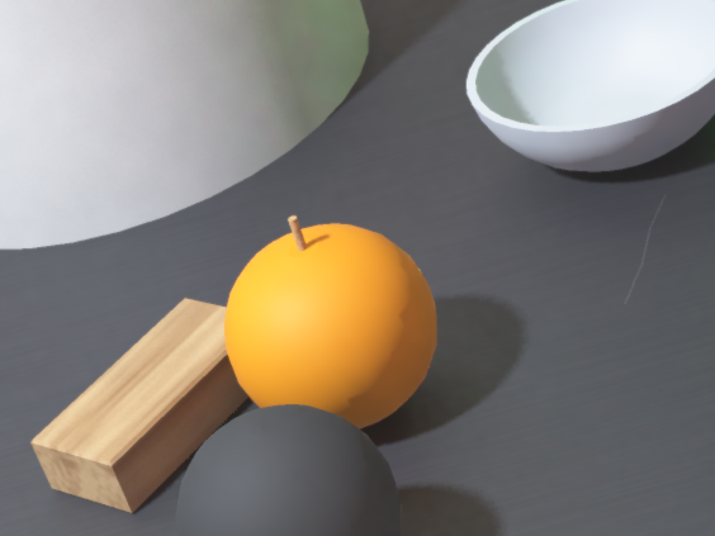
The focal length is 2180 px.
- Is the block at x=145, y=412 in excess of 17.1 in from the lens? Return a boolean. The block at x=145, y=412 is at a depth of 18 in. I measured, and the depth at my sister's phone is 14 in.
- true
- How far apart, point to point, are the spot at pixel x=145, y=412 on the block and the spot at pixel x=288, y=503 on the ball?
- The 3D distance between the spot at pixel x=145, y=412 on the block and the spot at pixel x=288, y=503 on the ball comes to 3.2 in.
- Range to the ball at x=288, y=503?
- The z-distance from the camera to the ball at x=288, y=503 is 15.1 in.
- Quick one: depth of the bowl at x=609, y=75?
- Along the camera's viewing axis, the bowl at x=609, y=75 is 21.2 in out.
